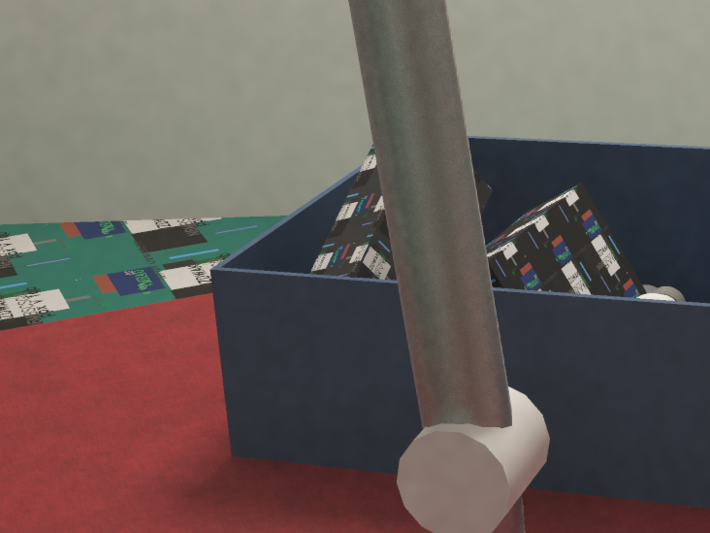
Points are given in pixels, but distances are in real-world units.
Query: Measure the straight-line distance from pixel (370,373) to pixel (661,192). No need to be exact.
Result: around 0.4 metres
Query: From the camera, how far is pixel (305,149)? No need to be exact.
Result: around 5.2 metres
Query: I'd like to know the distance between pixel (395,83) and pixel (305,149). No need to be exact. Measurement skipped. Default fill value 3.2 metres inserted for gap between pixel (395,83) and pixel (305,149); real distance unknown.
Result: around 3.4 metres
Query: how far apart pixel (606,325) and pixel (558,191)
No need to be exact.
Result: around 0.4 metres
